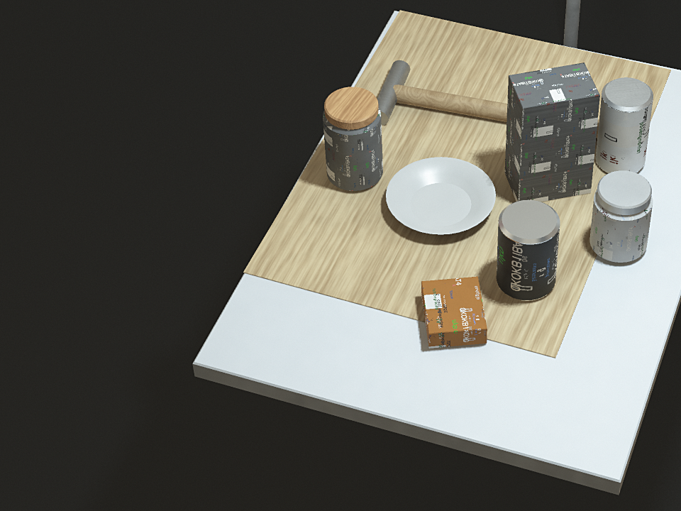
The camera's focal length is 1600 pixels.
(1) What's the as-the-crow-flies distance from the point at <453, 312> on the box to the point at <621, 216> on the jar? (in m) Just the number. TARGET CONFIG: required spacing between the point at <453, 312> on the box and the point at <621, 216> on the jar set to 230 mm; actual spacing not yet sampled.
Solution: 0.24
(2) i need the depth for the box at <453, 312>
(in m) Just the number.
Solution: 1.93
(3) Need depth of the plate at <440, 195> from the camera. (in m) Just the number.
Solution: 2.1
